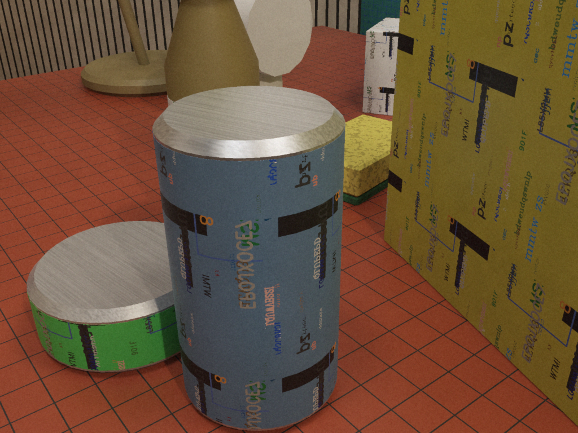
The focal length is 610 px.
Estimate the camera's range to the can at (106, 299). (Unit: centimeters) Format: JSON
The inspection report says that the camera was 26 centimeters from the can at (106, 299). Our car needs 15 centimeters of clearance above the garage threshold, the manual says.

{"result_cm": 26}

